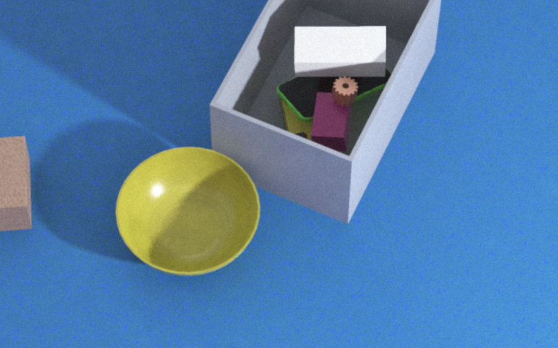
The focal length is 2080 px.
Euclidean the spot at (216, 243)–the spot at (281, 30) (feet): 1
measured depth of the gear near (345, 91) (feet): 8.9
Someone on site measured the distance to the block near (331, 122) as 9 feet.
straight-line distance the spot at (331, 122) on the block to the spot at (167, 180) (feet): 0.8
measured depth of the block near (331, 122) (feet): 9
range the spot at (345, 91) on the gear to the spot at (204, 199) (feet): 0.8
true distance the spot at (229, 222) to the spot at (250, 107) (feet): 0.6
